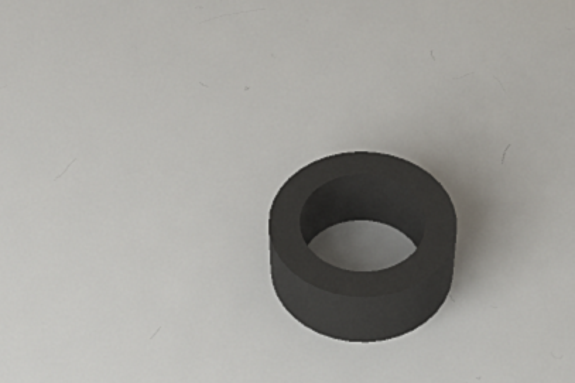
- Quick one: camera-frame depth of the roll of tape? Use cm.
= 43.5
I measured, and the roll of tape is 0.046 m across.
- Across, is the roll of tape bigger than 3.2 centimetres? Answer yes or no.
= Yes.
